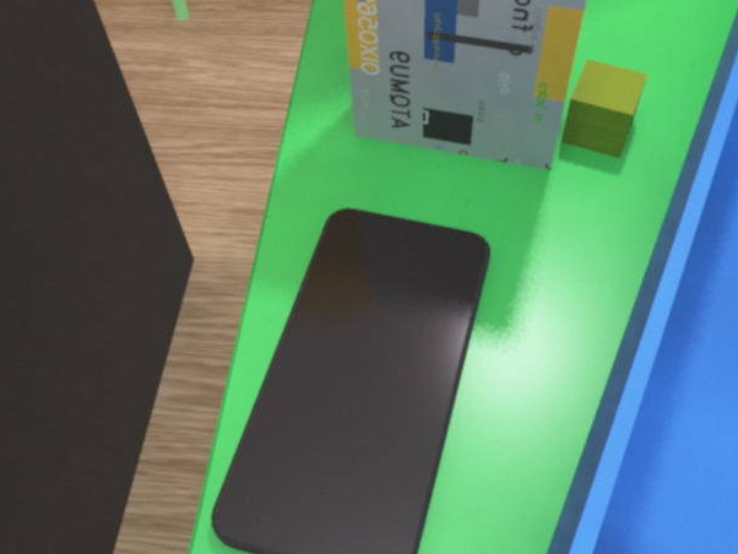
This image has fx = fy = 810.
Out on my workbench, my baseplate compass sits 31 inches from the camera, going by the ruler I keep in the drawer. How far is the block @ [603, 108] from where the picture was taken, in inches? 15 inches
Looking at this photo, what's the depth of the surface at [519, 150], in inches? 15 inches
